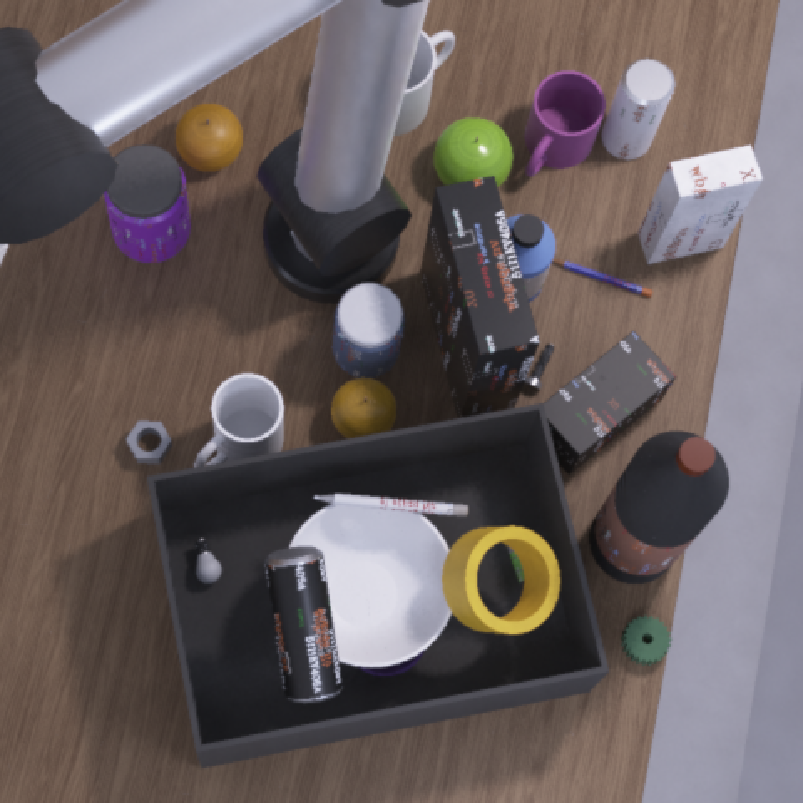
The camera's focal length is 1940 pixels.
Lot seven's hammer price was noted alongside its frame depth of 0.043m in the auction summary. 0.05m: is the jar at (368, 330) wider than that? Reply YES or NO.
YES.
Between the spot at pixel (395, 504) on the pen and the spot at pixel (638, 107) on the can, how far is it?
Taking depth into account, the spot at pixel (638, 107) on the can and the spot at pixel (395, 504) on the pen are 0.47m apart.
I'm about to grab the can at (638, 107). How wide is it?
The true width of the can at (638, 107) is 0.05m.
